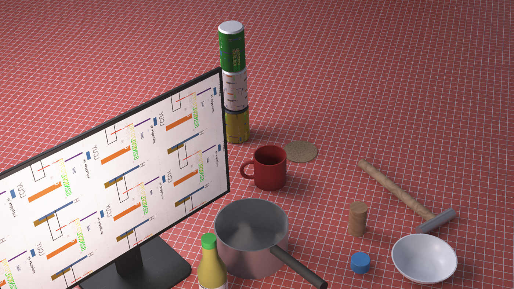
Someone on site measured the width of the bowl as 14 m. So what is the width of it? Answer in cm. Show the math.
14 m can't be right, so I'll go by the picture.
Depth: about 155.1 cm
Endpoints: (392, 258), (457, 258)
Span in pixels = 457 - 392 = 65 px
Focal length: about 690 px
True span = depth * span in pixels / focal length = 155.1 * 65 / 690 = 14.6 cm
